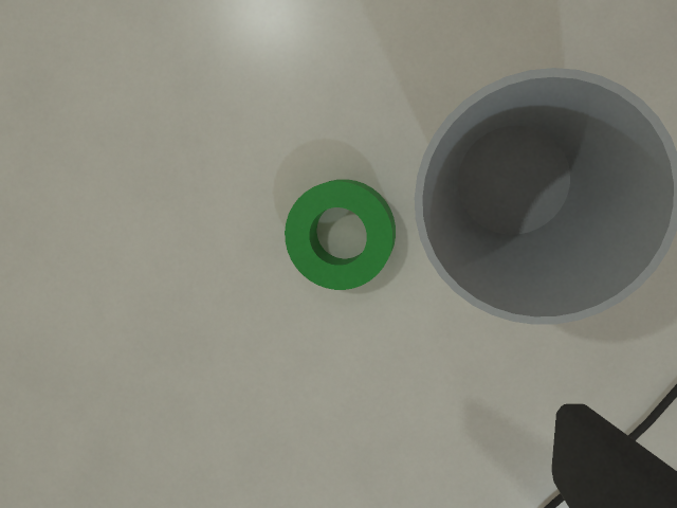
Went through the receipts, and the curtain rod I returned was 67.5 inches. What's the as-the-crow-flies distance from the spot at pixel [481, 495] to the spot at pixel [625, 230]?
Approximately 7.8 inches.
